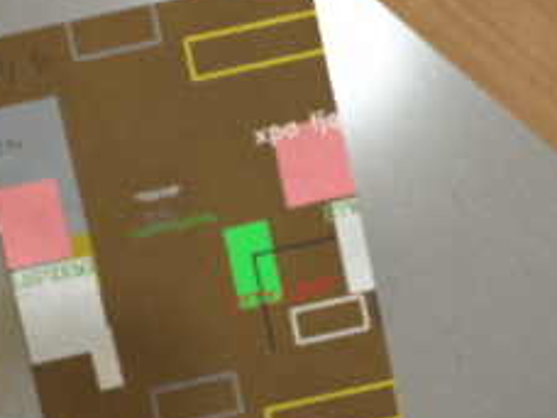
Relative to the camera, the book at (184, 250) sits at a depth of 278 mm.
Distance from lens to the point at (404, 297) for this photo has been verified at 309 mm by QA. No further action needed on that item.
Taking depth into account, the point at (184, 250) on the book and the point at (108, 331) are 38 mm apart.
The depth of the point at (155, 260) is 277 mm.
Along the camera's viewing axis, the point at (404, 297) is 309 mm out.
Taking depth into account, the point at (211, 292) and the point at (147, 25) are 93 mm apart.
